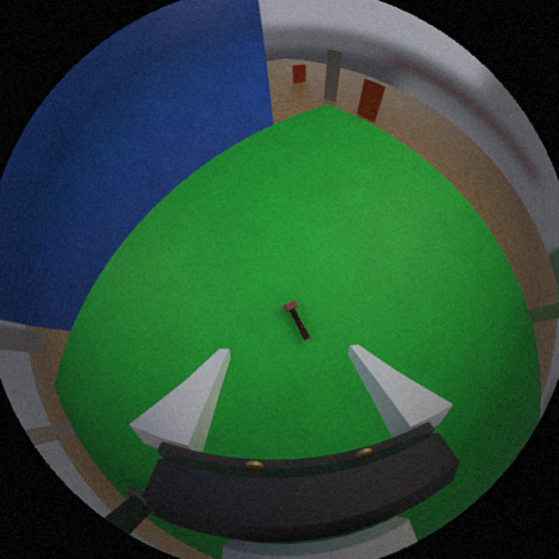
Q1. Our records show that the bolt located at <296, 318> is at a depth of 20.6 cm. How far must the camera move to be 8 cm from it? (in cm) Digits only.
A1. 12.6

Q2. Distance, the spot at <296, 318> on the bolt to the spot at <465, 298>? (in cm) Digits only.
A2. 30.1

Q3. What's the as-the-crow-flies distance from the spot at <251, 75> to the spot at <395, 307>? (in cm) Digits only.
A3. 75.1

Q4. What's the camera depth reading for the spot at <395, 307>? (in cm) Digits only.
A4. 21

